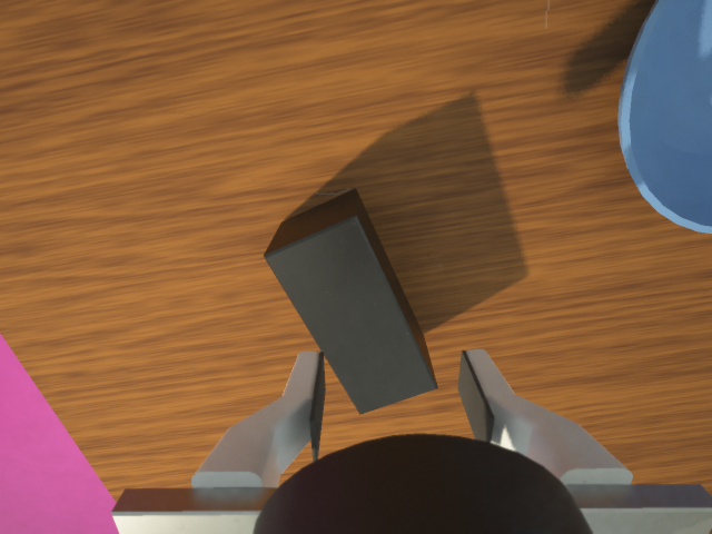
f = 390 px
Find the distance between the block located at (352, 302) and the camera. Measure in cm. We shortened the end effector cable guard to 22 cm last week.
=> The block located at (352, 302) sits about 16.6 cm away.
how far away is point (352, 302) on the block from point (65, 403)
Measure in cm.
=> Estimated: 21.9 cm.
